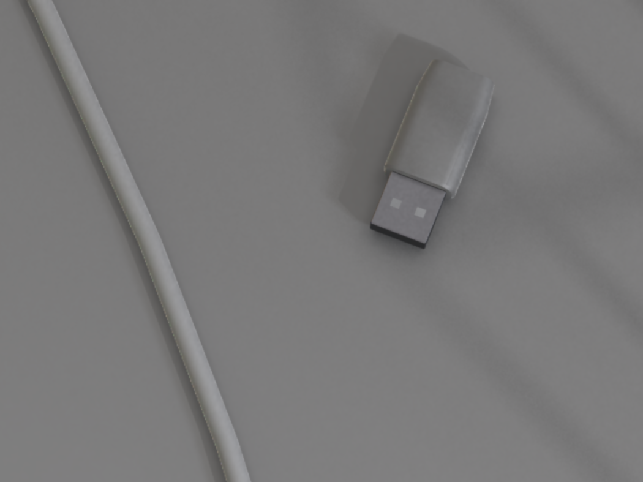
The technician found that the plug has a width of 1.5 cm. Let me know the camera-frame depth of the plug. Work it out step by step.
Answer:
Physical size = 1.5 cm (given)
Edge pixels: (395, 139), (465, 167)
Apparent size = √((465 − 395)² + (167 − 139)²) = 75 px
Focal length ≈ 2950 px
Distance = focal length × physical size / apparent size = 2950 × 1.5 / 75 = 59.0 cm
